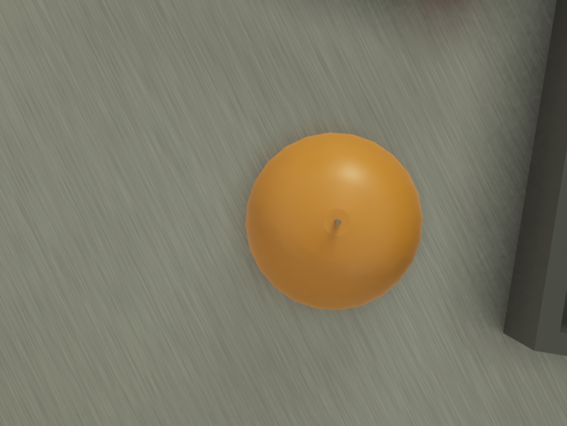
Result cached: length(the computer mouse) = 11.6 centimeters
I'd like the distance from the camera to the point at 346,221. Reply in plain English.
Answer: Estimated at 53.1 centimeters.
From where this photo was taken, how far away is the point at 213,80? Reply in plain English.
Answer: 60.3 centimeters from the camera.
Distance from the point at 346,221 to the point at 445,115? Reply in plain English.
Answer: Approximately 10.2 centimeters.
